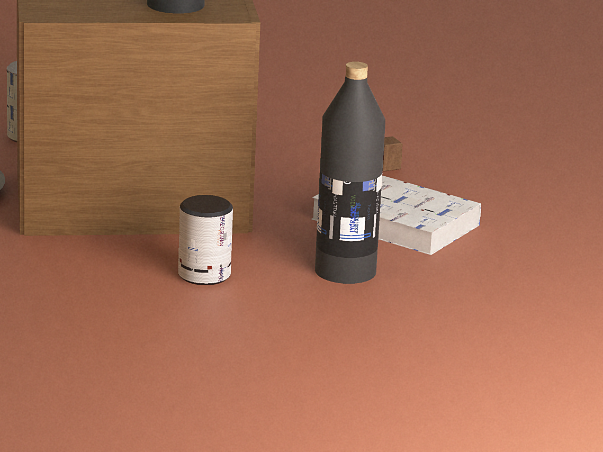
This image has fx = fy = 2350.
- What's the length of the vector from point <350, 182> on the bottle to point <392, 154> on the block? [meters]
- 0.46m
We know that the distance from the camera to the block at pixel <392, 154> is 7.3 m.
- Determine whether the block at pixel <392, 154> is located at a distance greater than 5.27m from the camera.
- Yes
